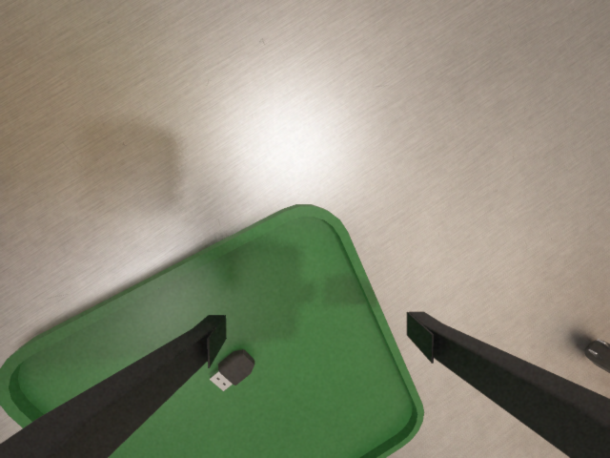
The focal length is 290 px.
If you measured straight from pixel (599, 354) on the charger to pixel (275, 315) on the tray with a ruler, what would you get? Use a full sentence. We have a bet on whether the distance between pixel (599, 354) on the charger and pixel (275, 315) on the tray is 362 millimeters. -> Measured point to point, pixel (599, 354) on the charger and pixel (275, 315) on the tray are 325 millimeters apart.
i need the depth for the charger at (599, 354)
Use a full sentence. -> Measured from the camera, the charger at (599, 354) is 281 millimeters away.
